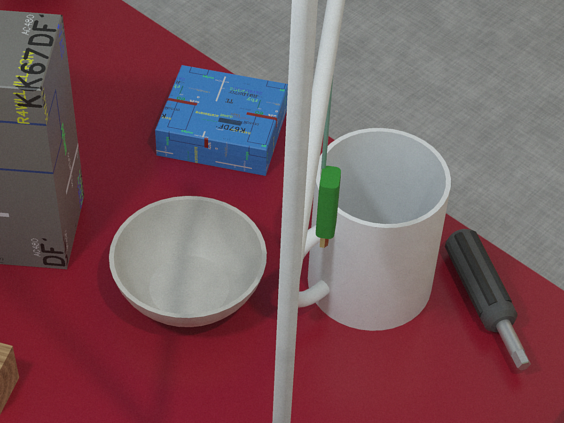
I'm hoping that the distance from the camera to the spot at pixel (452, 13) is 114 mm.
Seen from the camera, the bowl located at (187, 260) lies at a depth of 896 mm.
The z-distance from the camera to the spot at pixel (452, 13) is 2035 mm.
